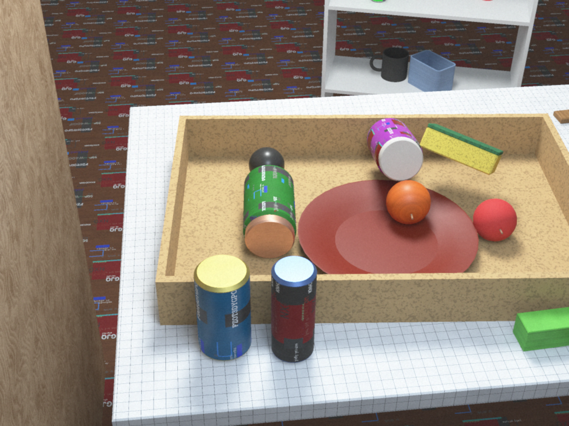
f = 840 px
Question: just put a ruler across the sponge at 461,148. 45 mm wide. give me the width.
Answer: 45 mm

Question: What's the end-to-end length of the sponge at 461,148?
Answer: Roughly 135 mm

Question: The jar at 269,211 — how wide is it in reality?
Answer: Roughly 85 mm

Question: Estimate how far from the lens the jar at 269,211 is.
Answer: Roughly 1343 mm

